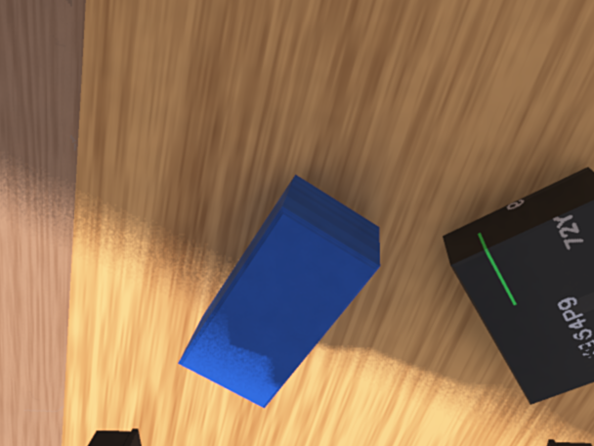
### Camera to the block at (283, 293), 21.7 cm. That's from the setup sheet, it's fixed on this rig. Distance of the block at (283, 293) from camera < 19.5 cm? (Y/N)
N.

